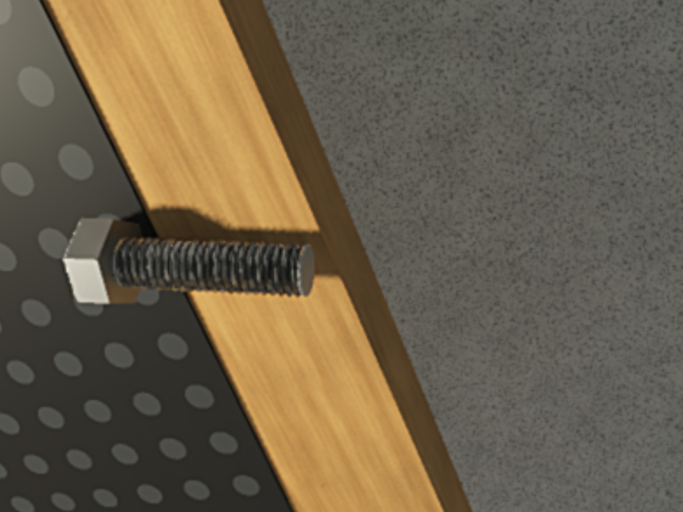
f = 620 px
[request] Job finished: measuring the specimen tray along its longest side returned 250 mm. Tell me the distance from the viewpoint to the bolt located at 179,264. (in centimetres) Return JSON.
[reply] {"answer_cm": 18}
